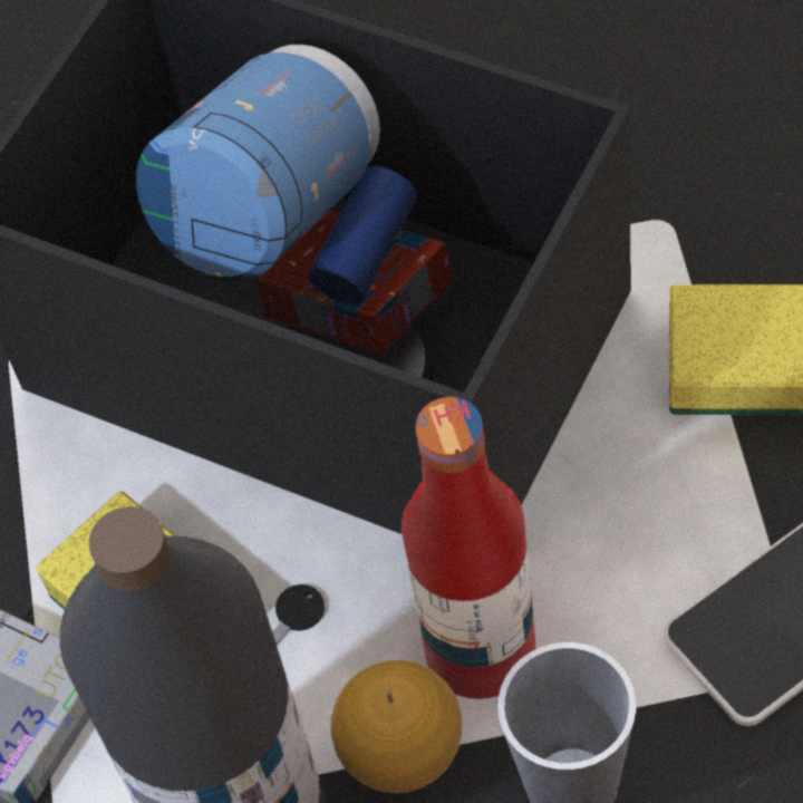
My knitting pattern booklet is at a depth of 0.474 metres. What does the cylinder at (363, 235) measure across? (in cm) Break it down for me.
Depth ≈ 122.0 cm
Endpoints: (337, 222), (390, 249)
Size in the image = √((390 - 337)² + (249 - 222)²) = 59 px
Focal length ≈ 2240 px
True size = depth × size in the image / focal length = 122.0 × 59 / 2240 = 3.2 cm
